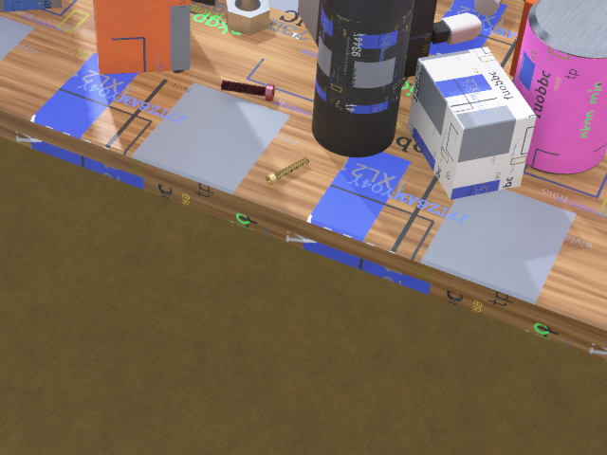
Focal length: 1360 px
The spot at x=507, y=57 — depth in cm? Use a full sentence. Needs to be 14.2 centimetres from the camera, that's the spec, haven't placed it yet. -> The camera is separated from the spot at x=507, y=57 by 105.1 centimetres.
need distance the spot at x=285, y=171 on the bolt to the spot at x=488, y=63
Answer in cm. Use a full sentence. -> The spot at x=285, y=171 on the bolt and the spot at x=488, y=63 are 15.8 centimetres apart.
